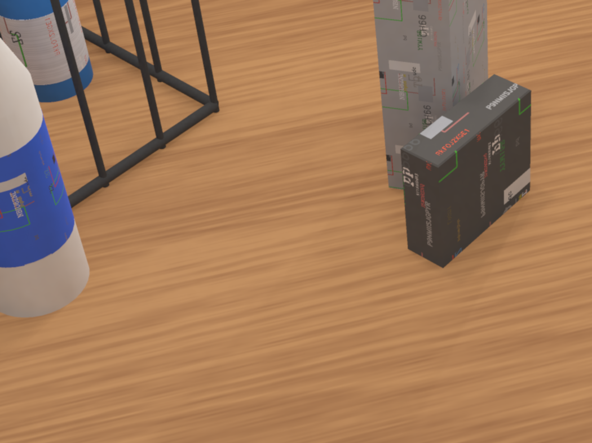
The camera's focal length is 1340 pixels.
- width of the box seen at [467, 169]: 96 millimeters
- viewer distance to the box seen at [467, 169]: 741 millimeters
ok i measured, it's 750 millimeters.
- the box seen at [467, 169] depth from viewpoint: 750 millimeters
